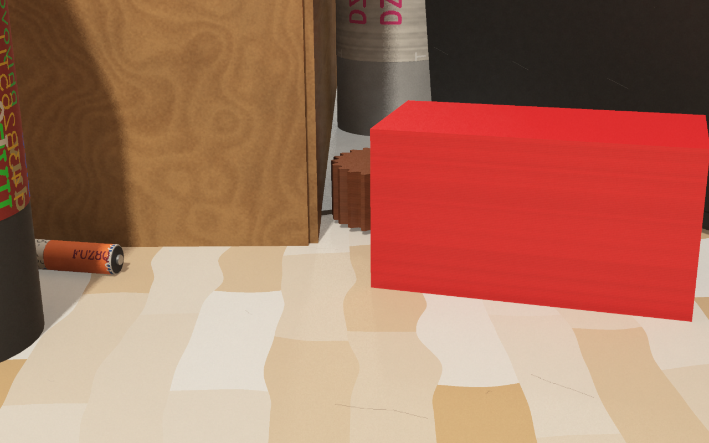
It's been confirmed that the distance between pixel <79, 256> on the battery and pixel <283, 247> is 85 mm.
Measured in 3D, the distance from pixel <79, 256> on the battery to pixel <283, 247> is 85 mm.
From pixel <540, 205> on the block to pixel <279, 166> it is 118 mm.
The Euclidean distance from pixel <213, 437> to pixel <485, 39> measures 309 mm.
